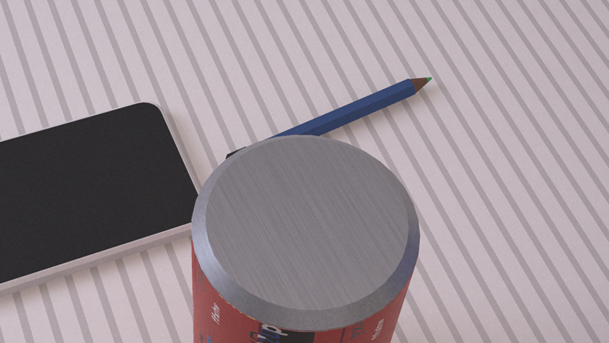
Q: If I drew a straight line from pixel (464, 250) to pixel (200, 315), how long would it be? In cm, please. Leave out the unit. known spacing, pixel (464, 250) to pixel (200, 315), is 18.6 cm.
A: 18.6
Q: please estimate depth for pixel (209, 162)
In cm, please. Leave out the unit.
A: 53.6
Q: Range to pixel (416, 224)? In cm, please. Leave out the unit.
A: 35.7
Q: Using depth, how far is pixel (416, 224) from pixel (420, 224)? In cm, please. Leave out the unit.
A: 16.8
